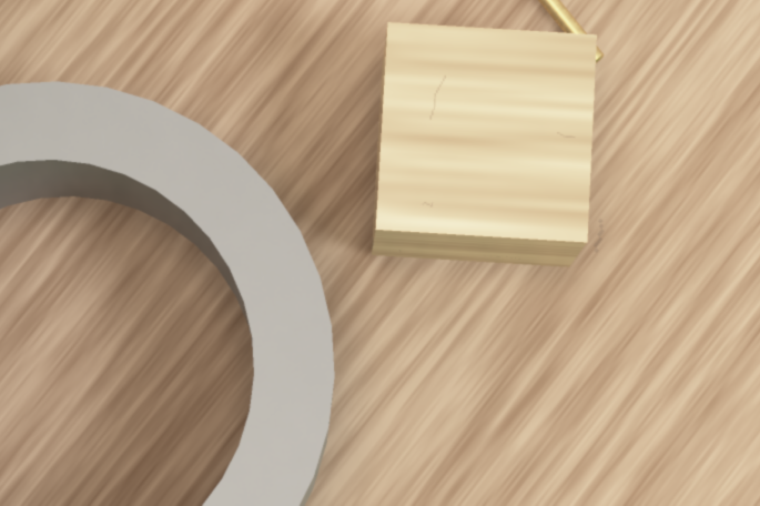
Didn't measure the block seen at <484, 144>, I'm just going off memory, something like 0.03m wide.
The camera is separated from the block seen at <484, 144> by 0.56m.
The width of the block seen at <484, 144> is 0.04m.
